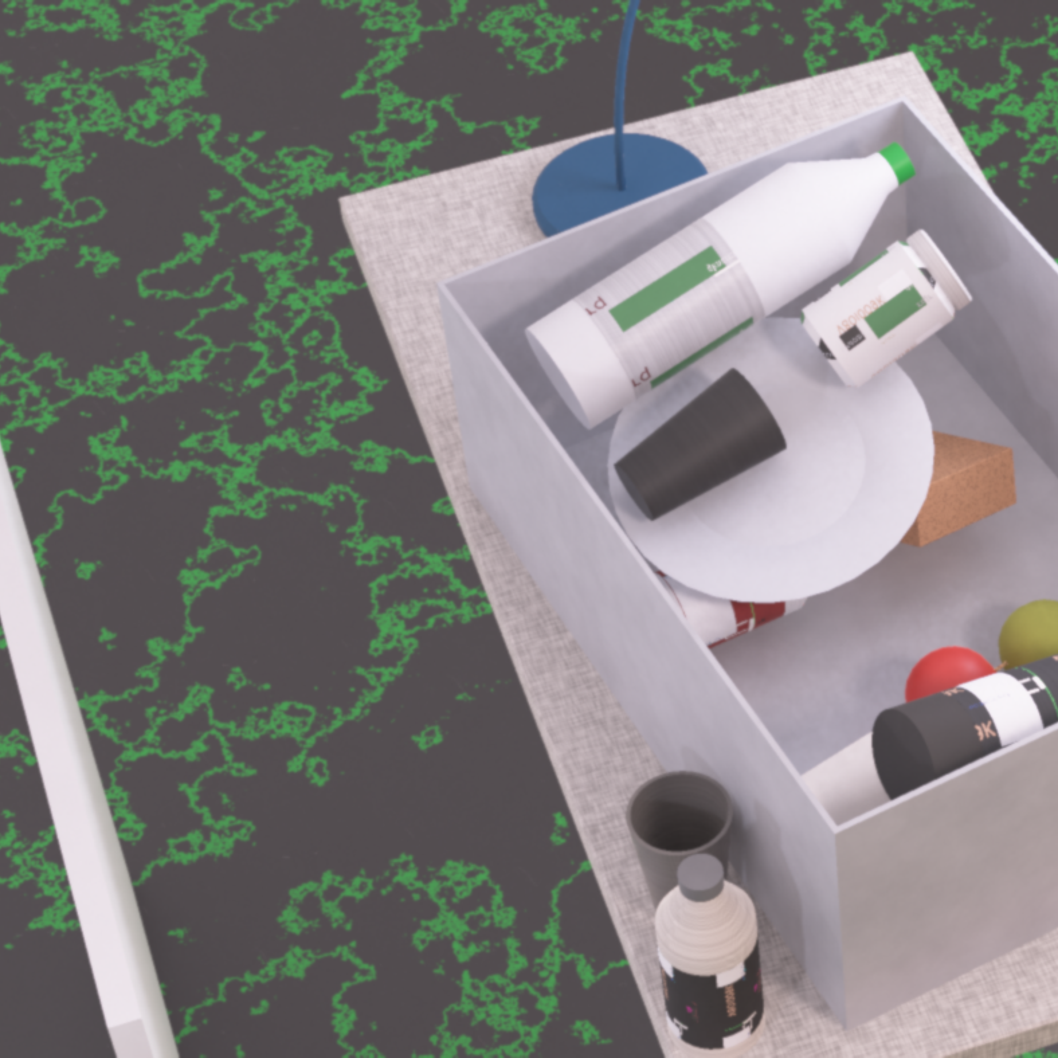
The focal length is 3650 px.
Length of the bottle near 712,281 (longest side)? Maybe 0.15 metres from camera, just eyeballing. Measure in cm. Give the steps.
Distance ≈ 269.7 cm
Opposite edges: (552, 382), (906, 157)
Apparent span = √((906 − 552)² + (382 − 157)²) = 419 px
Physical span = distance × apparent span / focal length = 269.7 × 419 / 3650 = 31.0 cm
